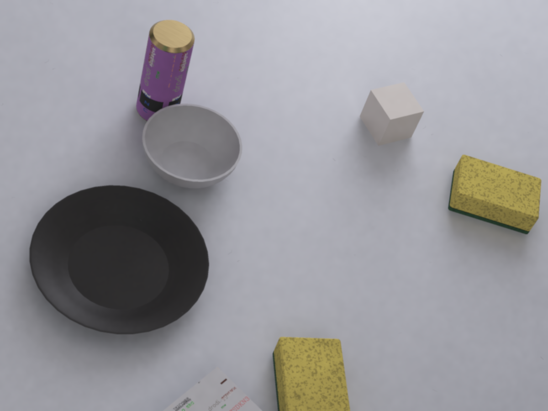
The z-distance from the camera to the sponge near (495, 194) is 1.37 metres.
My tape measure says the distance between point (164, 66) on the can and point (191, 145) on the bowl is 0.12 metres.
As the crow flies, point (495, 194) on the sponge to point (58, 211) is 0.56 metres.
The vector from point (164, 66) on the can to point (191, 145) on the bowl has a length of 0.12 metres.
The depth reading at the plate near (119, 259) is 1.28 metres.
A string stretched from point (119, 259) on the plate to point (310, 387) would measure 0.27 metres.
